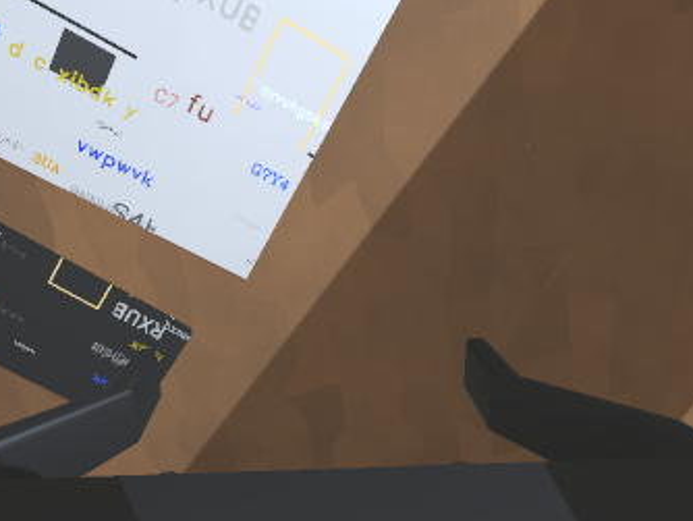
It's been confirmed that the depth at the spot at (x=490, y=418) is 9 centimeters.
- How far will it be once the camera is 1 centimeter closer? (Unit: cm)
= 8
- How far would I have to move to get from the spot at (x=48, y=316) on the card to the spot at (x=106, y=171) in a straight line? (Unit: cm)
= 6
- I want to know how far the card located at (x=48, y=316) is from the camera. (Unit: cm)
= 16
